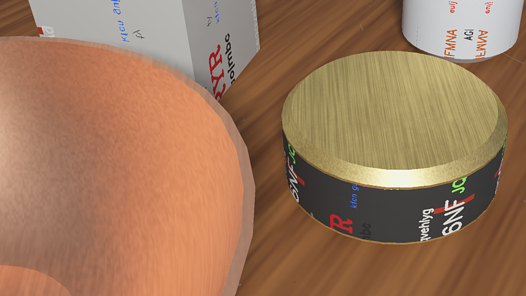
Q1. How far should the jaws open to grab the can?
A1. 3.1 inches

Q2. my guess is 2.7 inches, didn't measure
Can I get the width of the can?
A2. 3.1 inches

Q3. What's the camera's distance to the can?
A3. 8.8 inches

